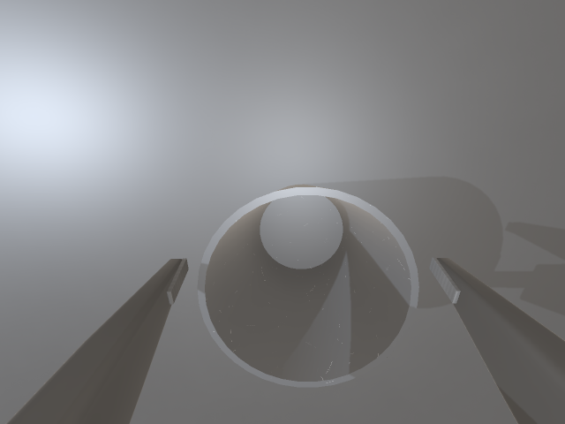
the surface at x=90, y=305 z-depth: 9.1 inches
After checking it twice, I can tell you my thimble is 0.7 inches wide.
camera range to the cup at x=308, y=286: 7.7 inches
